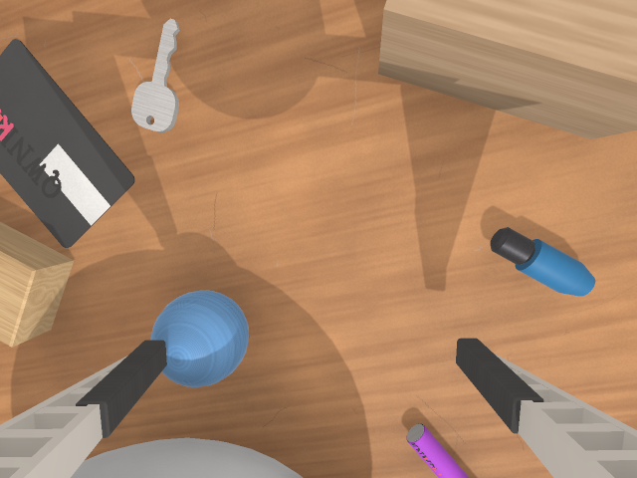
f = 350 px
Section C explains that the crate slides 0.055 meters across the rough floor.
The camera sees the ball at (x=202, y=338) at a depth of 0.133 meters.
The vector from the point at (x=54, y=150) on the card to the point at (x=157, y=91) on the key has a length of 0.062 meters.
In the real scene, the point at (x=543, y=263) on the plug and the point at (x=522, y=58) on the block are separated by 0.076 meters, point to point.
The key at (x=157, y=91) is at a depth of 0.155 meters.
